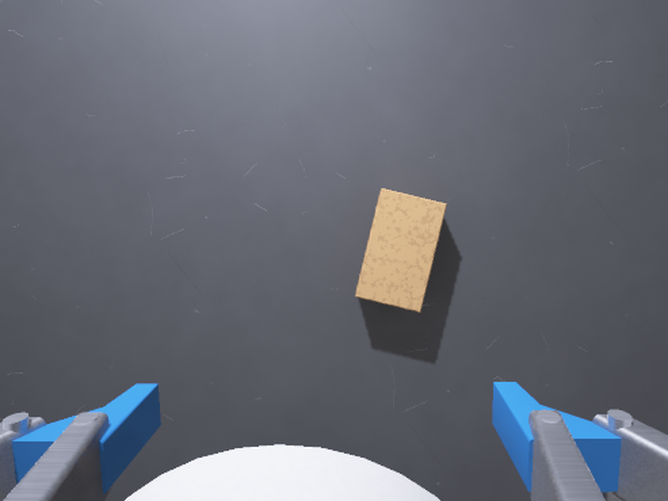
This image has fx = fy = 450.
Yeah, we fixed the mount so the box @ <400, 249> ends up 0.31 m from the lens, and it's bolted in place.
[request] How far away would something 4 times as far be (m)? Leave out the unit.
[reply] 1.24
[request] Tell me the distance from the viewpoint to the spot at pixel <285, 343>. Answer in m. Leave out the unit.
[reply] 0.351
